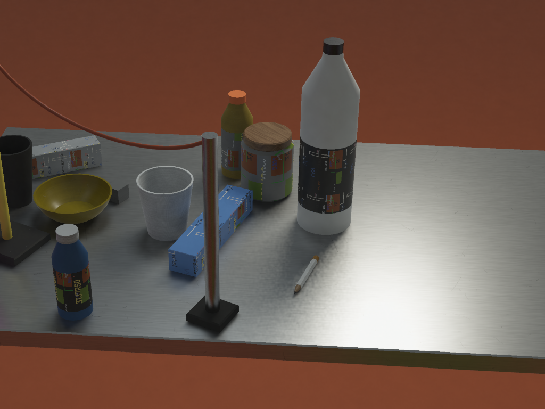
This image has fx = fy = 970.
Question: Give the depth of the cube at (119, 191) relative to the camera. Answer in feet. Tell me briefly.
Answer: Seen from the camera, the cube at (119, 191) lies at a depth of 5.3 feet.

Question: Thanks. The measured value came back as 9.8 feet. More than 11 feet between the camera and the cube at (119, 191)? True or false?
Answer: false

